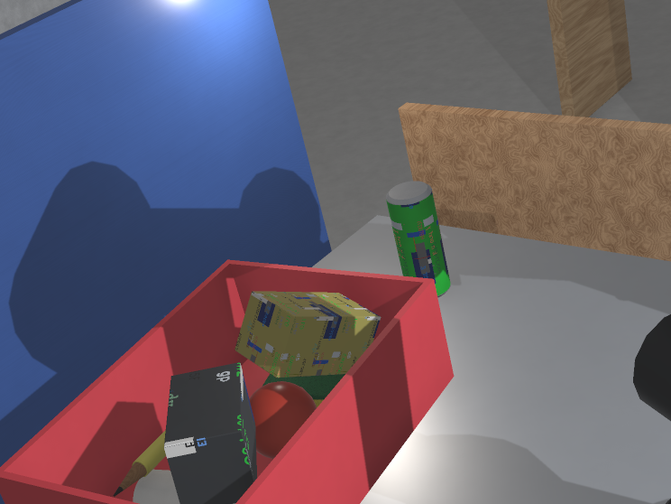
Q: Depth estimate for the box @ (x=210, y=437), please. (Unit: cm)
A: Somewhere near 99.6 centimetres.
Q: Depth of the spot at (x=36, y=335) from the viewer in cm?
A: The depth is 135.4 centimetres.
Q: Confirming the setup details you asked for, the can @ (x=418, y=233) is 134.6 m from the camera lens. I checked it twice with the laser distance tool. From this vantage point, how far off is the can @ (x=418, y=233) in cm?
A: About 134.6 centimetres, going by the photo. Is 134.6 m a typo?
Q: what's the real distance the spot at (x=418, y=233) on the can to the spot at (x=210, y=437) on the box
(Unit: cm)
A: I'd say 44 centimetres.
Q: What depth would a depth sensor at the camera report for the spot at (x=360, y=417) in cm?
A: I'd estimate 108.8 centimetres.
